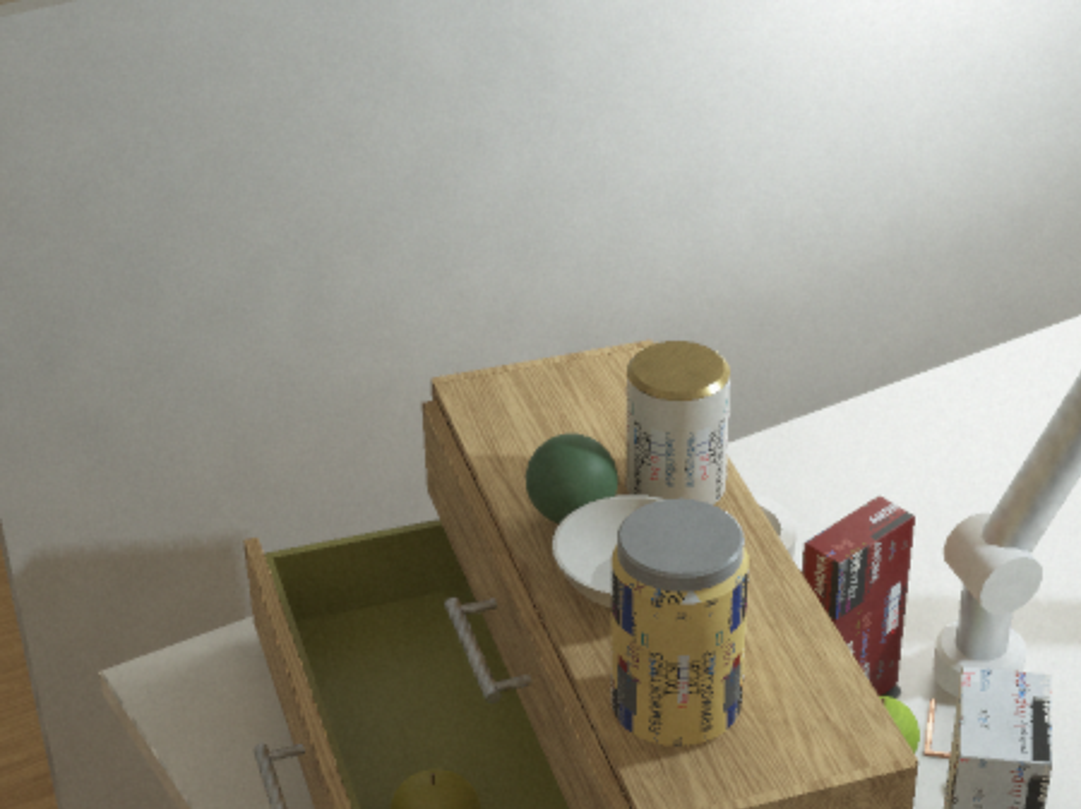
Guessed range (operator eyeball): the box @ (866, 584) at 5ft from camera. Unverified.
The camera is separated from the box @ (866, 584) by 5.6ft.
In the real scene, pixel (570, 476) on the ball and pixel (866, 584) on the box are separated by 0.9ft, point to point.
